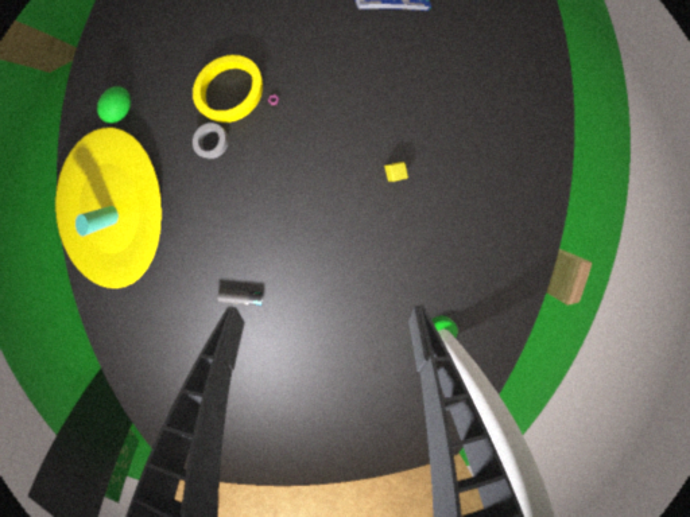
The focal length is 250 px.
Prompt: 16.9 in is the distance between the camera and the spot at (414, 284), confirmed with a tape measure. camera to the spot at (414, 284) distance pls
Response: 16.9 in

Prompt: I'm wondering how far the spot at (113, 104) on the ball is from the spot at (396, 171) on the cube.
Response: 16.9 in

